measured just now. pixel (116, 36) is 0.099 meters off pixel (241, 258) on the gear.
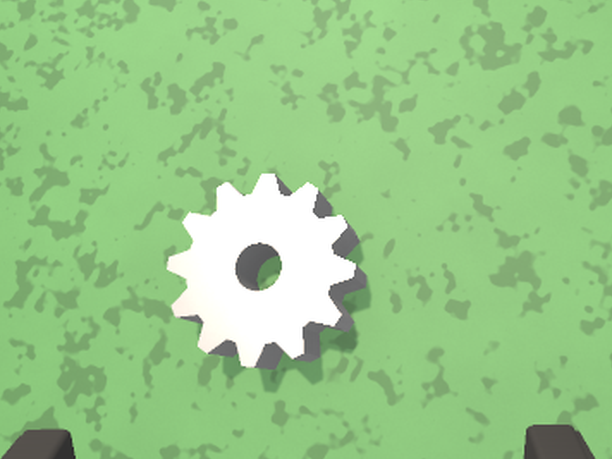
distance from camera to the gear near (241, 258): 0.186 meters
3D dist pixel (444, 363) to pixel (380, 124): 0.072 meters
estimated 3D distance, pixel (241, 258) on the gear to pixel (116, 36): 0.099 meters
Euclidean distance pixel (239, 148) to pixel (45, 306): 0.077 meters
